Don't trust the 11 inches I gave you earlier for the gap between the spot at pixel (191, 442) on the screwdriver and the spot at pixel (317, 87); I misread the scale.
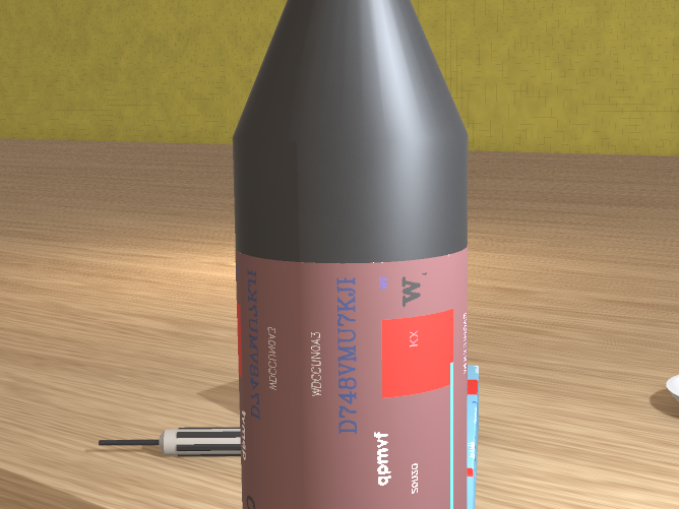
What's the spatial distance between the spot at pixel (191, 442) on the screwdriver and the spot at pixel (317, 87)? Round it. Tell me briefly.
Straight line: 13 inches.
